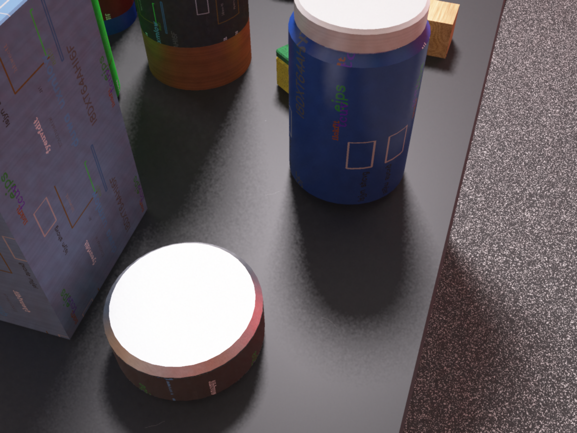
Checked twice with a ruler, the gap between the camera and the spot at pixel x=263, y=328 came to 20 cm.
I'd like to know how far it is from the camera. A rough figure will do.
20 cm

